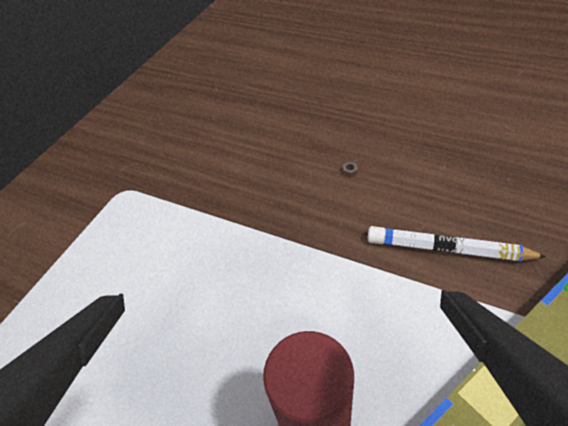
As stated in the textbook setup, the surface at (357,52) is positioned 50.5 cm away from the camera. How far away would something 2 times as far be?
101 cm.

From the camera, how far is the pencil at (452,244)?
31.7 cm.

